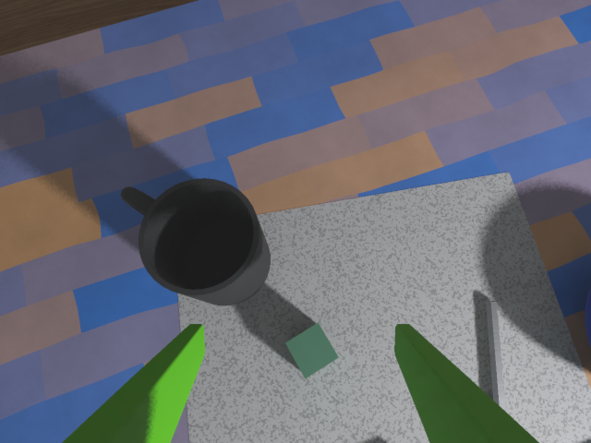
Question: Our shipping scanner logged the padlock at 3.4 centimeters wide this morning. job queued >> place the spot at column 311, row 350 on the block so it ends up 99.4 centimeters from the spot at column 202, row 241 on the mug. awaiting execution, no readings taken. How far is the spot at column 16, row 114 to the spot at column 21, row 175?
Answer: 5.9 centimeters

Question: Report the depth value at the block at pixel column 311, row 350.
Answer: 23 centimeters

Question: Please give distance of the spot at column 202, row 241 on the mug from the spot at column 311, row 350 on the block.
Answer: 11.2 centimeters

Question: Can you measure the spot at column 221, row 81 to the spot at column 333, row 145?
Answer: 11.4 centimeters

